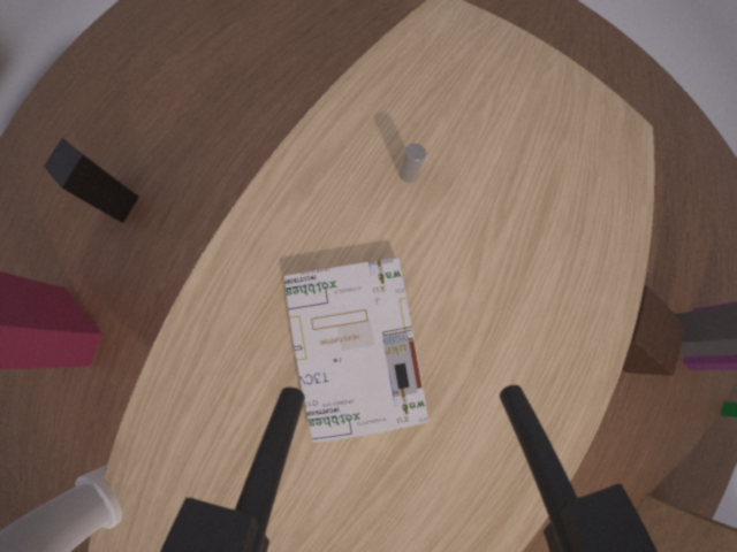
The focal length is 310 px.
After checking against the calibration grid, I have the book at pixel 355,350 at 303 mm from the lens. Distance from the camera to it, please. 303 mm
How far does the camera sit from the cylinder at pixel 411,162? ~312 mm
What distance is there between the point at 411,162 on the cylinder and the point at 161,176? ~1581 mm
